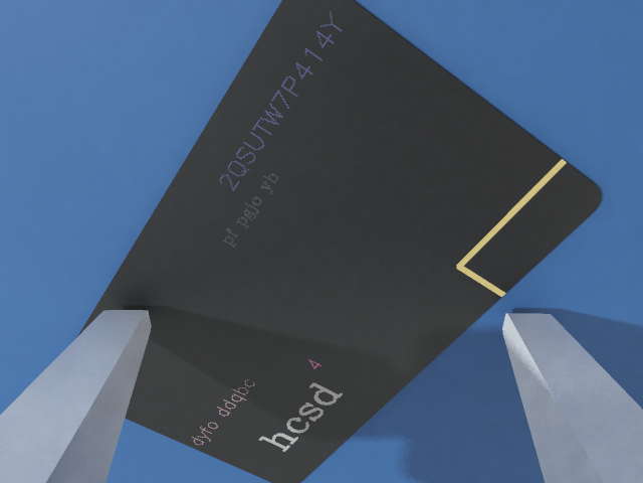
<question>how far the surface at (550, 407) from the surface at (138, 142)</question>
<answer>2.6 inches.</answer>
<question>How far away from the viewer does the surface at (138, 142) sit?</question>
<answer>3.2 inches.</answer>
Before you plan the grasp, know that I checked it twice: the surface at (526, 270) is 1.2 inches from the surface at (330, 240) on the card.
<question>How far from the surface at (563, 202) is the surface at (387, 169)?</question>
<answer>1 inch.</answer>
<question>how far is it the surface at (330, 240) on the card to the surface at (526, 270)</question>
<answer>1.2 inches.</answer>
